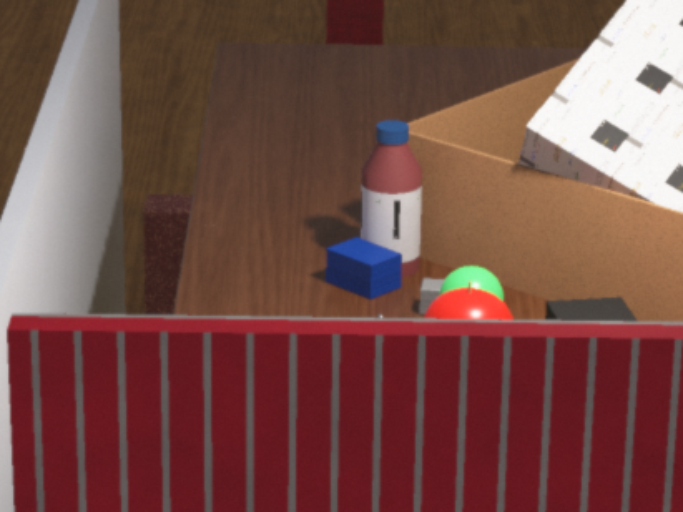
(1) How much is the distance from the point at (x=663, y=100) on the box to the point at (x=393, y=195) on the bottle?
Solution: 10.3 inches
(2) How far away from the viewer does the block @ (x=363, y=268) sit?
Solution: 88.9 inches
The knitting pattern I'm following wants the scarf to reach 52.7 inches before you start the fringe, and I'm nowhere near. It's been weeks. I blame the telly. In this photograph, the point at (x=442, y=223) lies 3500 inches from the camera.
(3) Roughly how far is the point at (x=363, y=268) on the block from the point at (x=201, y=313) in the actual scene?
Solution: 6 inches
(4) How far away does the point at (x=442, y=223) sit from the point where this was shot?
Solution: It looks closer to 91.7 inches, so I'd double-check that 3500 inches.
